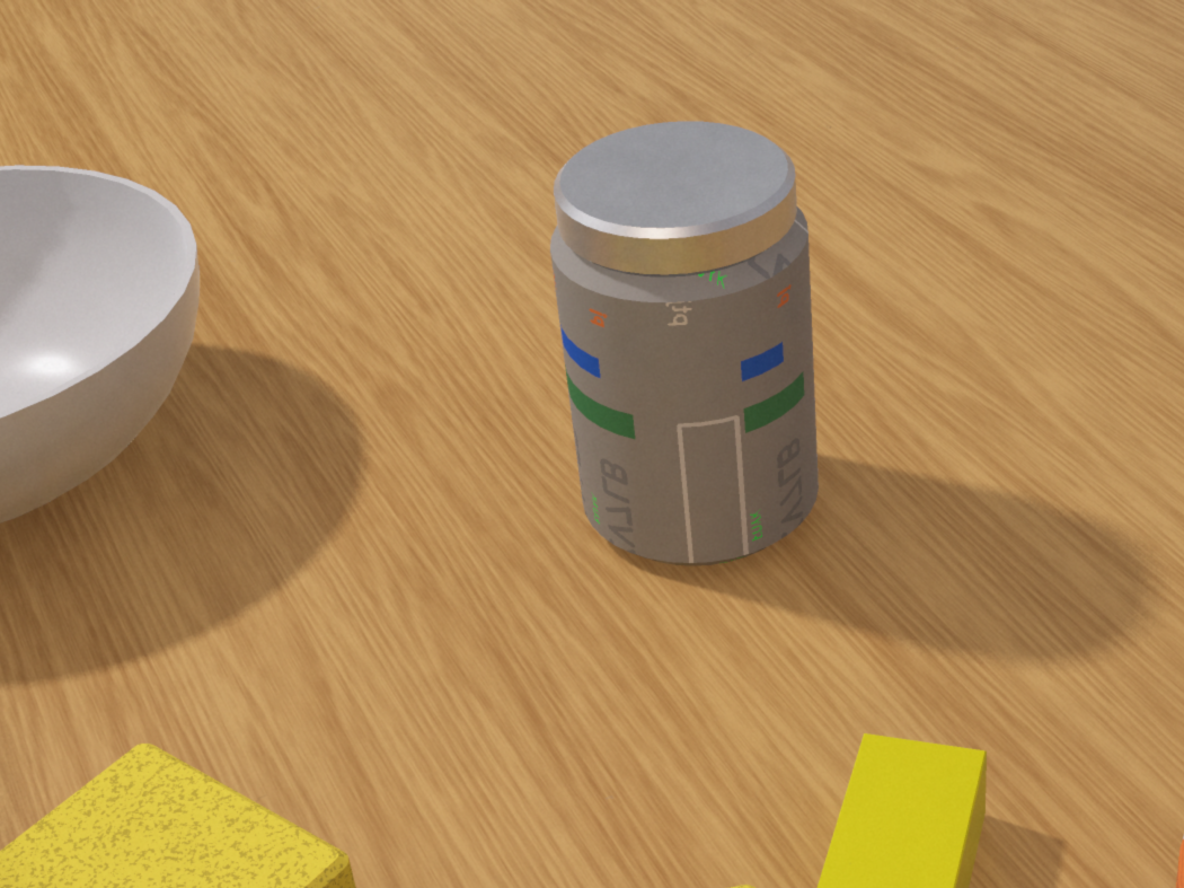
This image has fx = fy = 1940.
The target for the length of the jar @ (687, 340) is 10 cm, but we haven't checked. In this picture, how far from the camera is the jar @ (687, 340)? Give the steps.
Actual size ≈ 12.9 cm
Edge pixels: (673, 122), (696, 565)
Apparent size = sqrt((696 - 673)^2 + (565 - 122)^2) = 444 px
Distance from the camera = focal length * actual size / apparent size = 1940 * 12.9 / 444 = 56.4 cm
